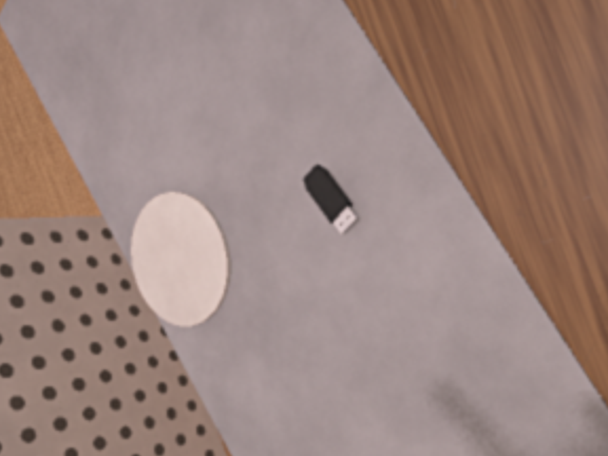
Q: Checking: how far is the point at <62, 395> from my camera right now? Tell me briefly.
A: The camera is 0.708 metres from the point at <62, 395>.
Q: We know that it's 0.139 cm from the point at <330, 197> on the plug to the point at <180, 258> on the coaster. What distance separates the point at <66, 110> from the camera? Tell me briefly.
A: That's 0.501 metres.
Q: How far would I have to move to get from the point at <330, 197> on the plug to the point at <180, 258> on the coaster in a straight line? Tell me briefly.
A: That 0.139 cm doesn't fit this picture. I'd estimate 0.139 metres.
